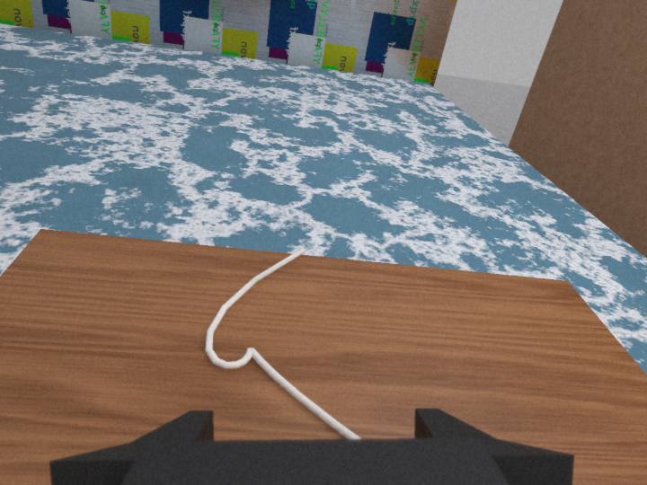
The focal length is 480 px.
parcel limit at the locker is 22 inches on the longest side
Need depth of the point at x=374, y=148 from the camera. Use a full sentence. Relative to the camera, the point at x=374, y=148 sits at a depth of 22 inches.
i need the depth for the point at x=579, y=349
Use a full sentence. The distance from the camera to the point at x=579, y=349 is 11.7 inches.
